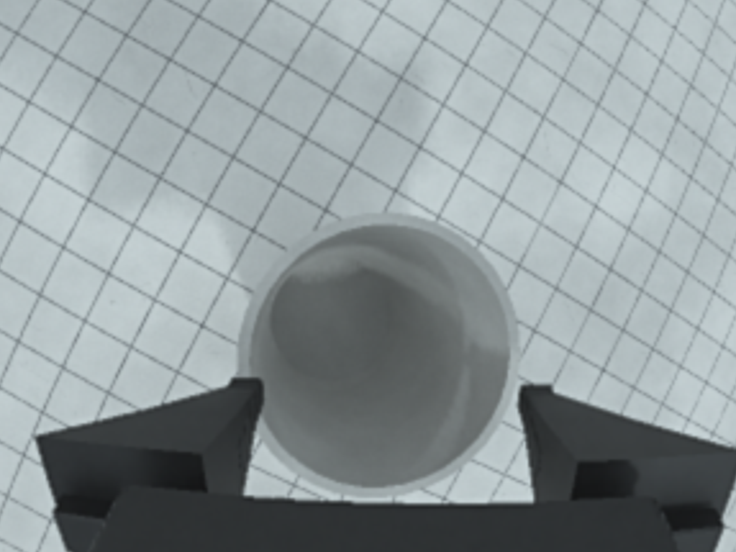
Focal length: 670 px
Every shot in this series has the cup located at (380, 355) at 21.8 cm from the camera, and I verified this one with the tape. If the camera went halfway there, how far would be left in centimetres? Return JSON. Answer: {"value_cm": 10.9}
